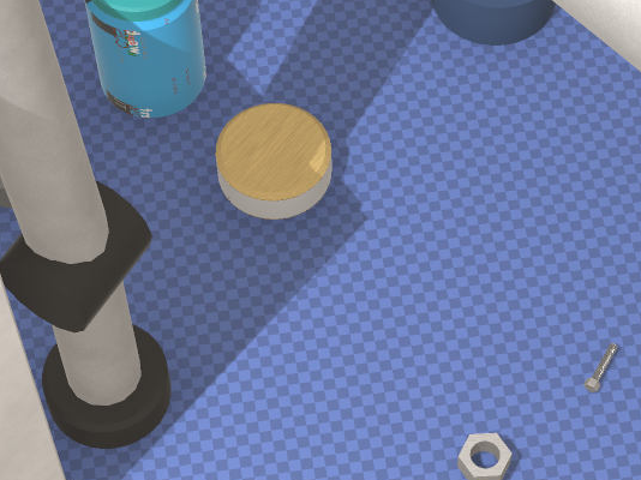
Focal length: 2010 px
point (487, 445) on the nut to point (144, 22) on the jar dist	0.4 m
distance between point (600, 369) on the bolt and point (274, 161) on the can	0.3 m
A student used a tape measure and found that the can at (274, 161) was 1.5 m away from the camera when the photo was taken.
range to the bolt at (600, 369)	1.4 m
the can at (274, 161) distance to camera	1.5 m
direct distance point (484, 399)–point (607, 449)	0.1 m
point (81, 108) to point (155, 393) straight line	0.3 m
